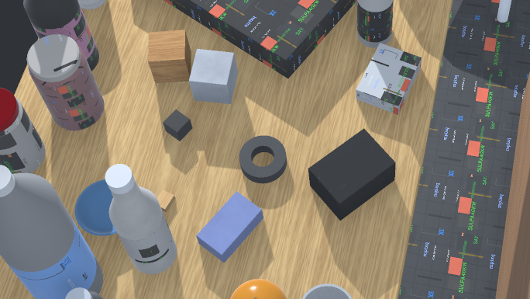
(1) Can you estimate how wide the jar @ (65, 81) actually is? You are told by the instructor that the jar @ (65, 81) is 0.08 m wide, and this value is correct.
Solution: 0.08 m
